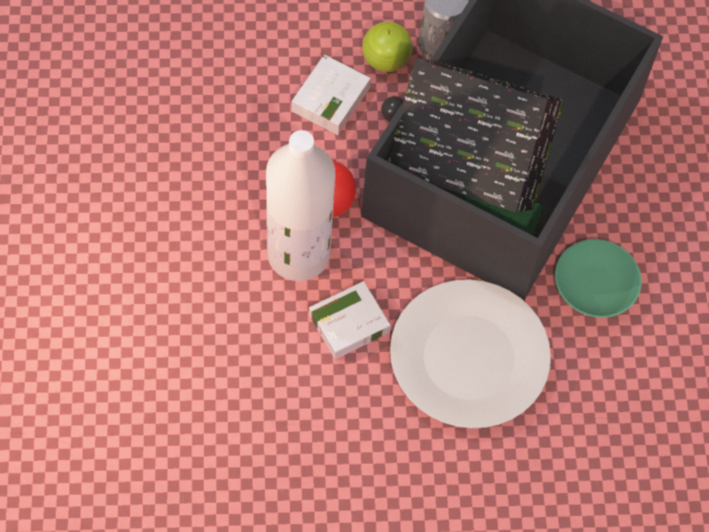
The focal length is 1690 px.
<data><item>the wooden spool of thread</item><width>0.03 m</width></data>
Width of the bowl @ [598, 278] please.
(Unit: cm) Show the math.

Distance from the camera ≈ 234.9 cm
Edge pixels: (556, 278), (641, 278)
Span in pixels = 641 - 556 = 85 px
Actual span = distance from the camera · span in pixels / focal length = 234.9 · 85 / 1690 = 11.8 cm
